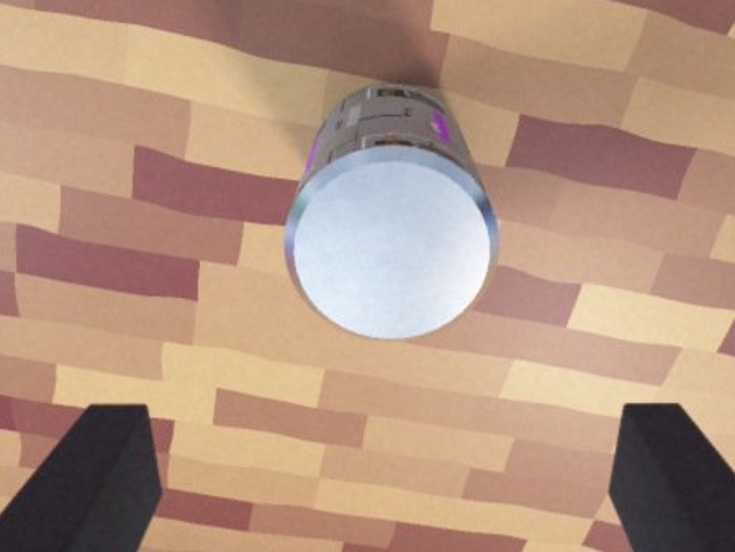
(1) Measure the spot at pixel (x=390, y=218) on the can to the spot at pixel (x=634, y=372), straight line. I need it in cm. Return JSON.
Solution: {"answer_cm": 22.8}
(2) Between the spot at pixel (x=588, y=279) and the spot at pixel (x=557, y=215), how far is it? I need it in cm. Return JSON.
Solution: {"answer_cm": 4.2}
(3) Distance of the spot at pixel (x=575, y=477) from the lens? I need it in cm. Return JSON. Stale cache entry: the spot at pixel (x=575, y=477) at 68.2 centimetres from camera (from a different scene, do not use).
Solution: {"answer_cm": 41.1}
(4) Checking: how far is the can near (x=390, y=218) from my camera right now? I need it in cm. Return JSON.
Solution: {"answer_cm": 21.5}
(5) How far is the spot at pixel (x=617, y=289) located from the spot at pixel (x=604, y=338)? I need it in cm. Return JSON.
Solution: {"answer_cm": 3.1}
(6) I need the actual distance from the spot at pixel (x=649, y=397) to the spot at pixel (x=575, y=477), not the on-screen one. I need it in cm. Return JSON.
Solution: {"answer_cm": 7.2}
